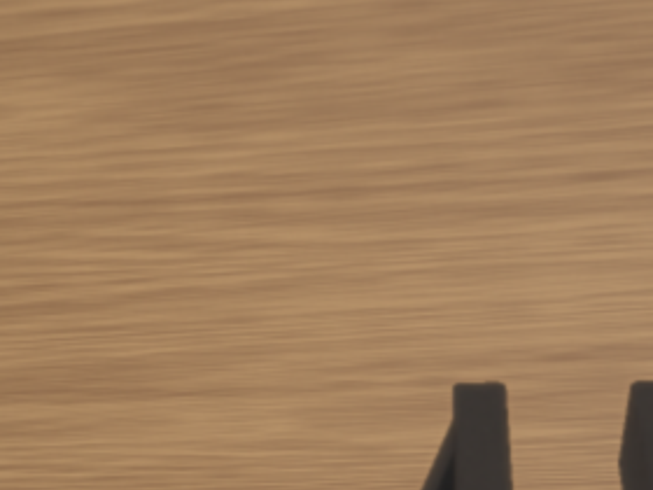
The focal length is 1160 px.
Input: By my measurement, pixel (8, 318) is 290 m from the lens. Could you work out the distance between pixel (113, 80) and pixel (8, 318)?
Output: 84 millimetres
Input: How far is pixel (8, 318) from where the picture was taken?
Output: That 290 m doesn't fit this picture. I'd estimate 287 millimetres.
